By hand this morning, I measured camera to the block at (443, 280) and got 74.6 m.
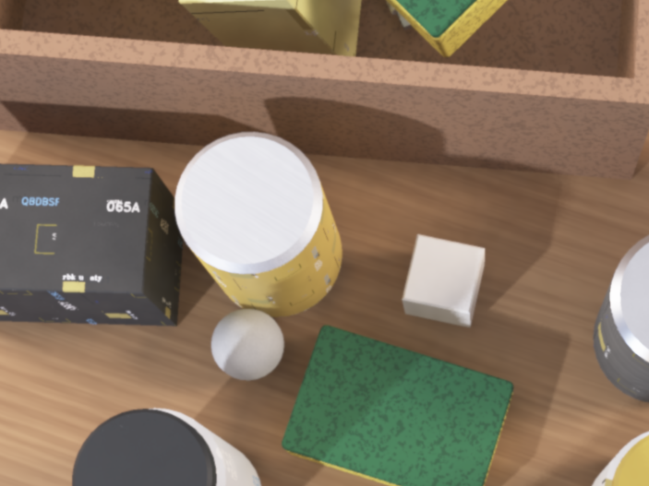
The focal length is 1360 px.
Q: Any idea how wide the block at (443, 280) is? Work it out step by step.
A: 74.6 m can't be right, so I'll go by the picture.
Depth ≈ 74.6 cm
Edges: (408, 272), (478, 288)
Apparent span = √((478 − 408)² + (288 − 272)²) = 72 px
Real span = depth × apparent span / focal length = 74.6 × 72 / 1360 = 3.9 cm
